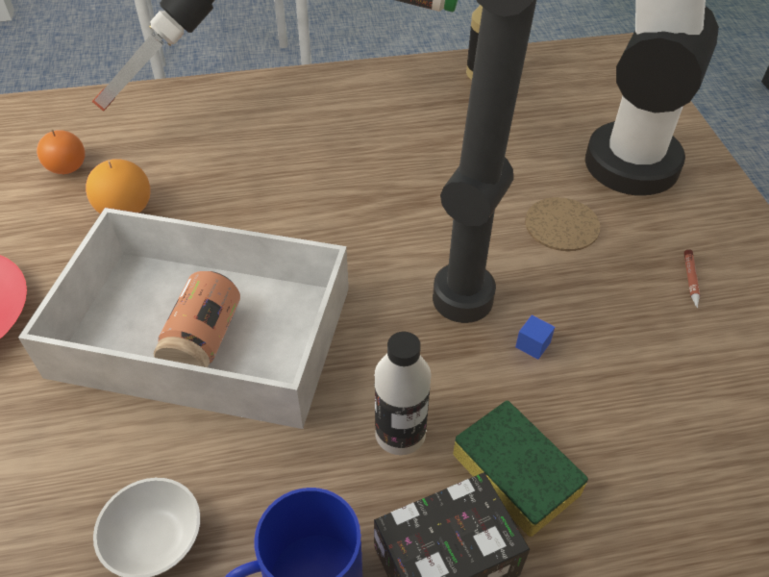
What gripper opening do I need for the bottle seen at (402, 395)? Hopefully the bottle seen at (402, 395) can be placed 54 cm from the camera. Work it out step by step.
Distance from the camera ≈ 70.8 cm
Edge pixels: (375, 393), (429, 393)
Size in the image = 429 - 375 = 54 px
Focal length ≈ 750 px
True size = distance from the camera * size in the image / focal length = 70.8 * 54 / 750 = 5.1 cm
